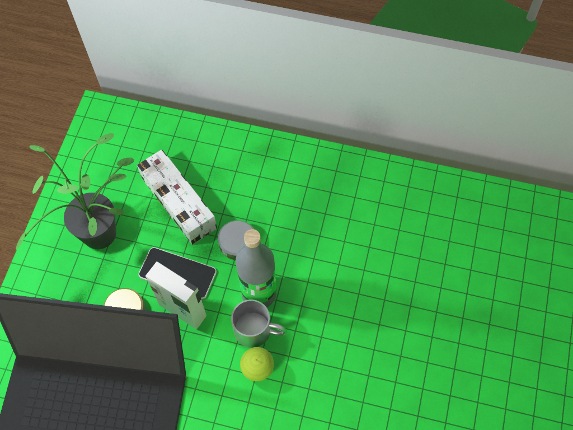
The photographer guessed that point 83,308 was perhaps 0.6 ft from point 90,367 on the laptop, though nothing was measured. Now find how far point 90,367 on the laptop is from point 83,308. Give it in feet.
Close to 0.7 ft.
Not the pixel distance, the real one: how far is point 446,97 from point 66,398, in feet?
Estimated: 3.4 ft.
